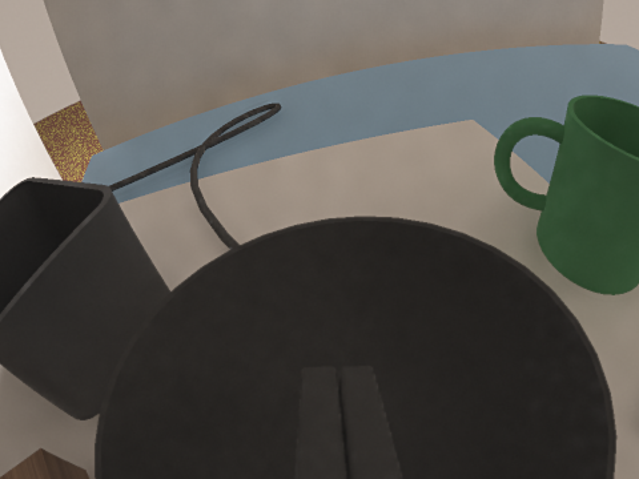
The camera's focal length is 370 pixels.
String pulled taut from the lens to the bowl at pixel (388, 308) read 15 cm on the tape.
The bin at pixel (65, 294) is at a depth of 12.2 cm.
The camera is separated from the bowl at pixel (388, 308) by 15 cm.
